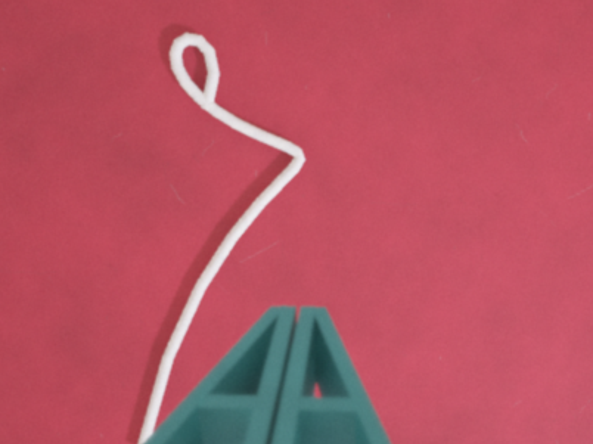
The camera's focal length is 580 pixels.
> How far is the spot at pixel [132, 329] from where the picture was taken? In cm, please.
33.2 centimetres
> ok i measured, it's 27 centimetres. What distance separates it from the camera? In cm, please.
27 centimetres
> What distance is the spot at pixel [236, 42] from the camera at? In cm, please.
26.3 centimetres
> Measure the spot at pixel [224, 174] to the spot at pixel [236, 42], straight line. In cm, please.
5.8 centimetres
